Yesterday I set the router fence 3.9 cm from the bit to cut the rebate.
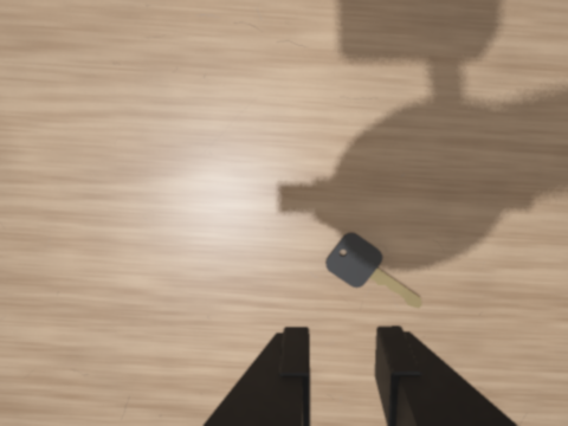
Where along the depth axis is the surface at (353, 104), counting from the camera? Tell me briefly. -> Approximately 20.4 cm.
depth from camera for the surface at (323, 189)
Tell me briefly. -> About 21.3 cm.
